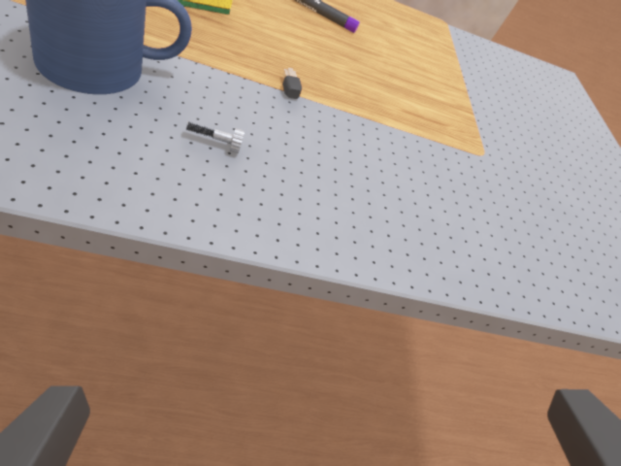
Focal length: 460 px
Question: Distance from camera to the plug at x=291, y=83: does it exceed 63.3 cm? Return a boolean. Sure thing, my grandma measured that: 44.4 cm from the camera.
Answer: false

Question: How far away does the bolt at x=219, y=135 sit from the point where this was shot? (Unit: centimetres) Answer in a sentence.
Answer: The depth at the bolt at x=219, y=135 is 37 cm.

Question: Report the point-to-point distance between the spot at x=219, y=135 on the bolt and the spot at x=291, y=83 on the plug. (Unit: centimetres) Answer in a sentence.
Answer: As the crow flies, the spot at x=219, y=135 on the bolt to the spot at x=291, y=83 on the plug is 11.3 cm.

